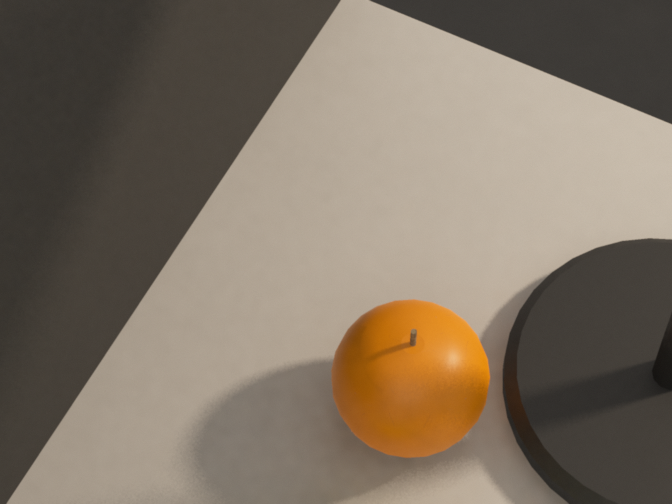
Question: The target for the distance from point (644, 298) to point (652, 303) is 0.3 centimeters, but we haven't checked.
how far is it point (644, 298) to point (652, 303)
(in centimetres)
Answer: 0.4 centimeters

